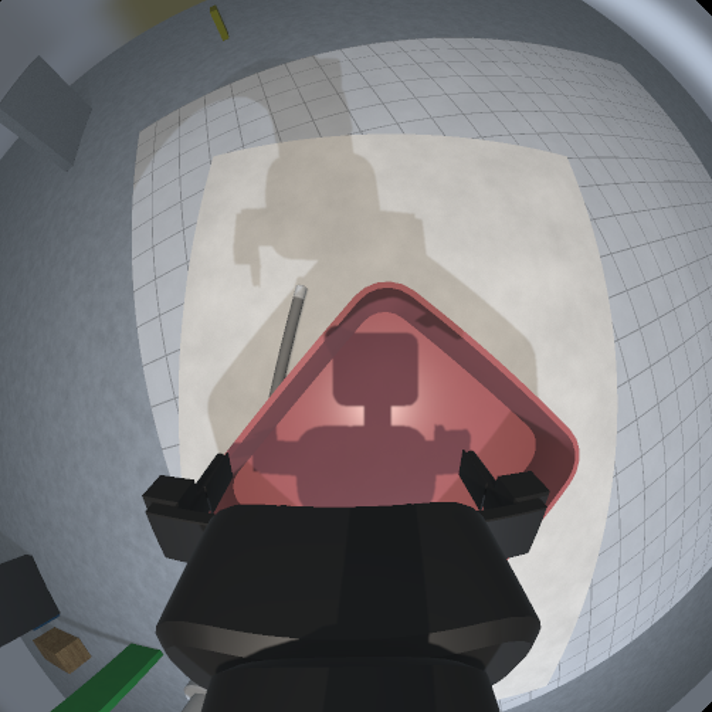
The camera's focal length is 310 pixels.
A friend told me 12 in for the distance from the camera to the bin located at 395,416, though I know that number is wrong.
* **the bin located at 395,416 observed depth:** 9 in
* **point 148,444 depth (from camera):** 36.3 in
